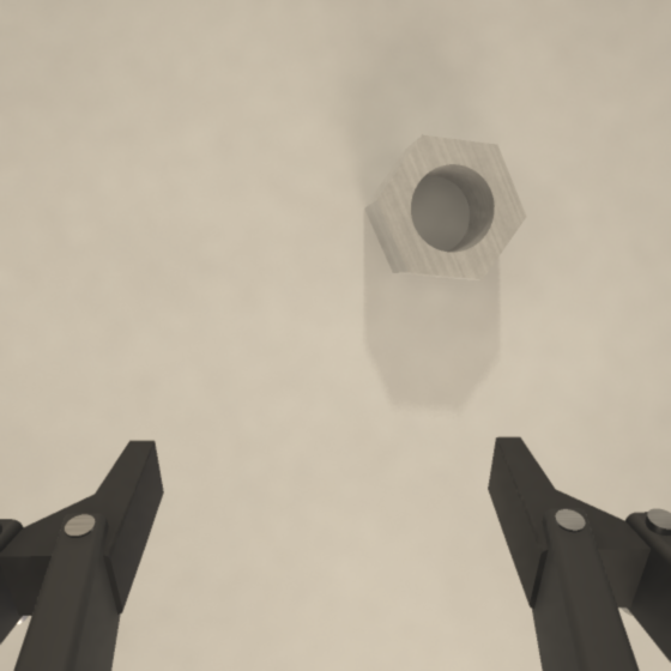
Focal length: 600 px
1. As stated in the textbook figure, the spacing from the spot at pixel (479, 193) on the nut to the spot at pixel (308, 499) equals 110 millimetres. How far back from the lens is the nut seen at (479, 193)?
182 millimetres
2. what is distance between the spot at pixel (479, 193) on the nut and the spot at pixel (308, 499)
110 millimetres
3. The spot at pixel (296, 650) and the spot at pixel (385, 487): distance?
62 millimetres
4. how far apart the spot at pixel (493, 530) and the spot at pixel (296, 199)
128 millimetres
